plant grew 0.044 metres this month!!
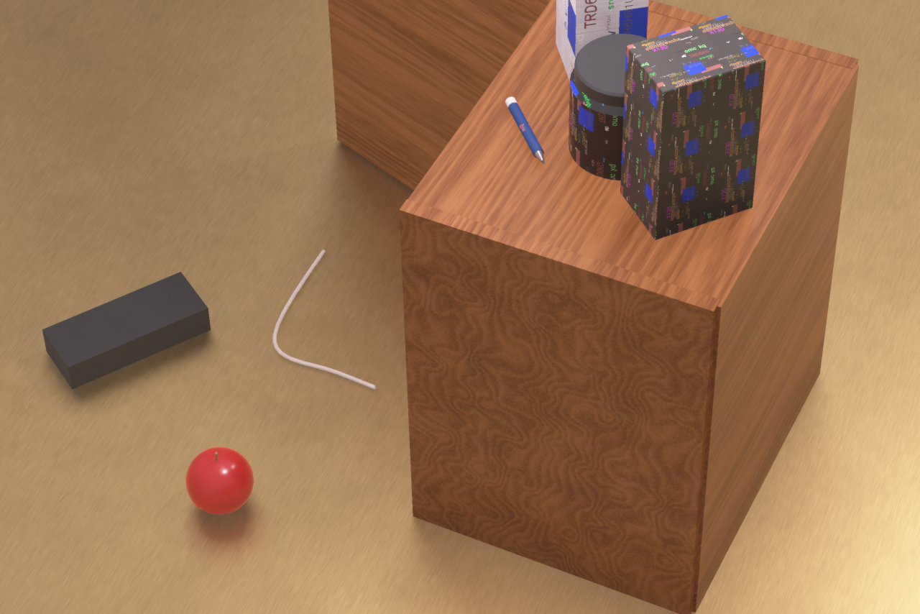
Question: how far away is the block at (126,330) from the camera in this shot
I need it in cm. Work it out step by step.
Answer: Physical span ≈ 7.0 cm
Edges: (114, 299), (140, 359)
Span in the image = sqrt((140 - 114)^2 + (359 - 299)^2) = 65 px
Focal length ≈ 2530 px
Depth = focal length * physical span / span in the image = 2530 * 7.0 / 65 = 272.5 cm
